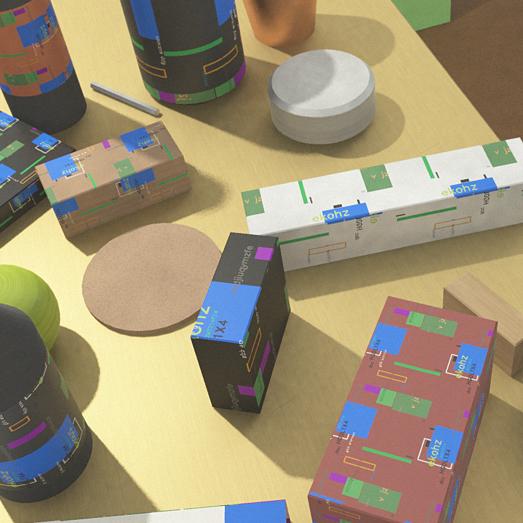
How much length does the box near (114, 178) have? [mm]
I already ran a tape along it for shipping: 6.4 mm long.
Roughly 98 mm. The 6.4 mm figure must have the wrong number or unit.
